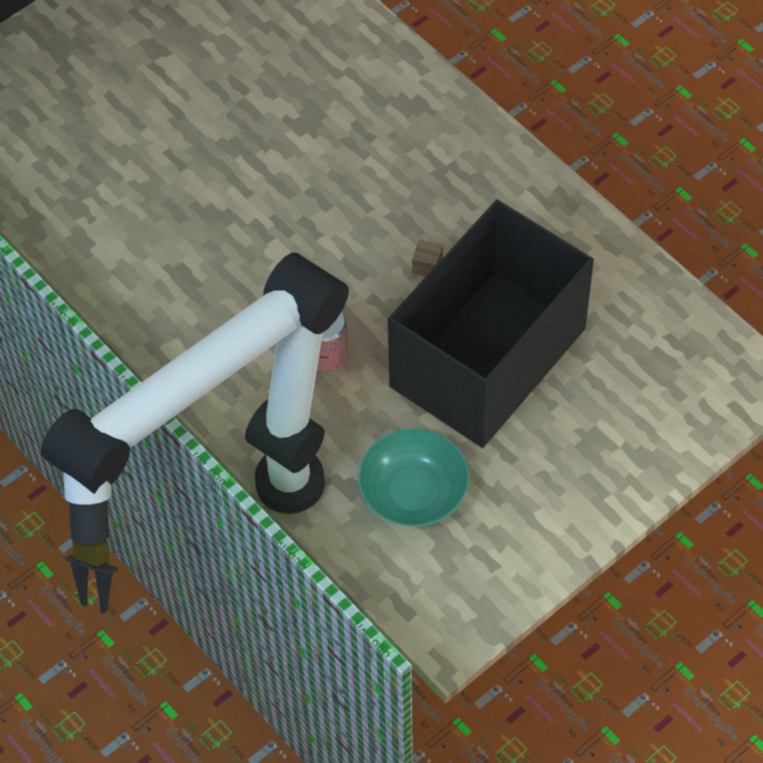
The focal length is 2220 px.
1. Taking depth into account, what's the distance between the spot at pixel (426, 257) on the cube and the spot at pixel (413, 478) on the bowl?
About 0.42 m
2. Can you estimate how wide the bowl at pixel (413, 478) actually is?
About 0.18 m
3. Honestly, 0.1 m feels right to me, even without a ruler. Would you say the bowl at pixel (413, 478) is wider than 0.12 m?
Yep
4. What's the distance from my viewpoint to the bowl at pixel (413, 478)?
About 3.72 m
